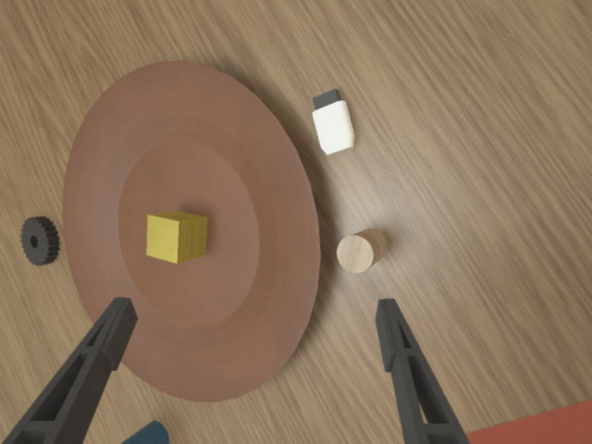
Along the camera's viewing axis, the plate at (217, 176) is 29.9 centimetres out.
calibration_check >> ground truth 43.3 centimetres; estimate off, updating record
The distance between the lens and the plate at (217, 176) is 43.3 centimetres.
